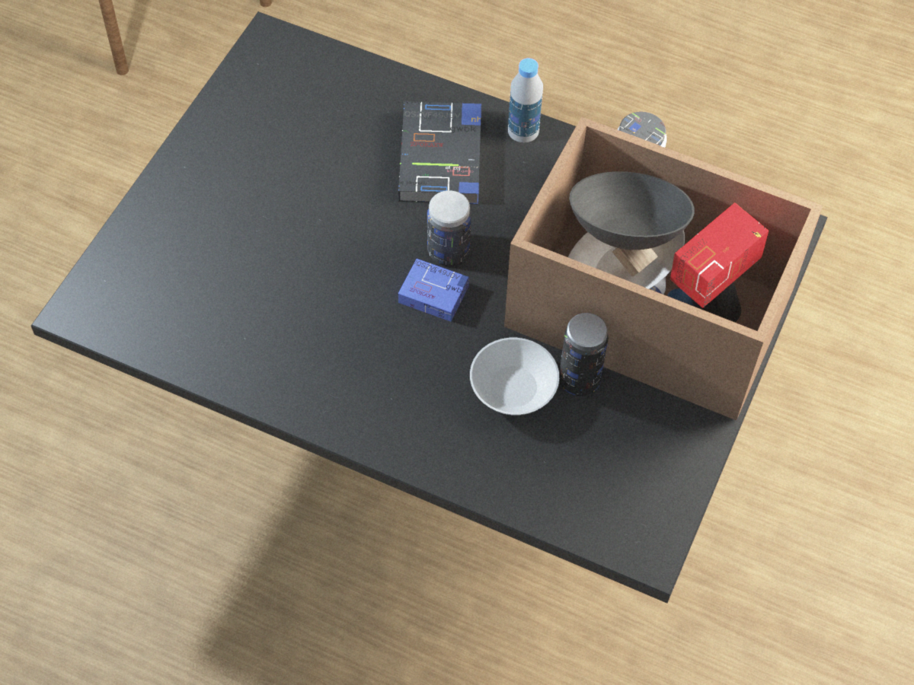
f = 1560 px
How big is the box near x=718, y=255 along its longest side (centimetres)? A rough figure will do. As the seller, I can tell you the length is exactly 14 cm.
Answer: 14 cm end to end.
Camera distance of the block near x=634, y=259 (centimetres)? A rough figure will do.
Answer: That's 224 cm.
